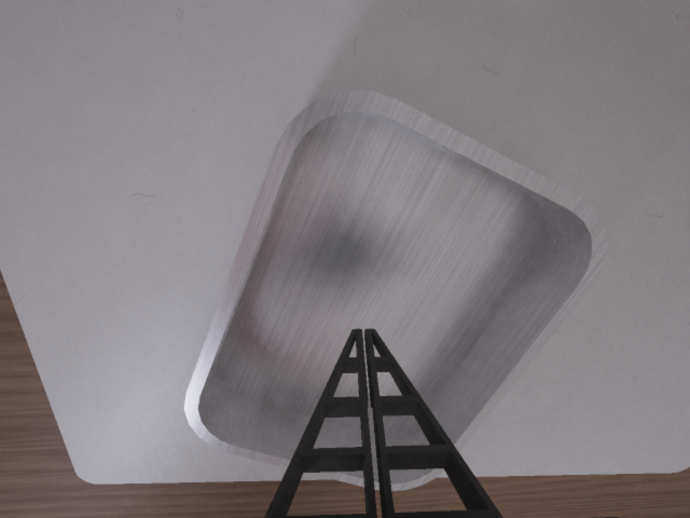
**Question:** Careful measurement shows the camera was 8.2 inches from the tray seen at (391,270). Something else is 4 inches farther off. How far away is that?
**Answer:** That would be 12.2 inches.

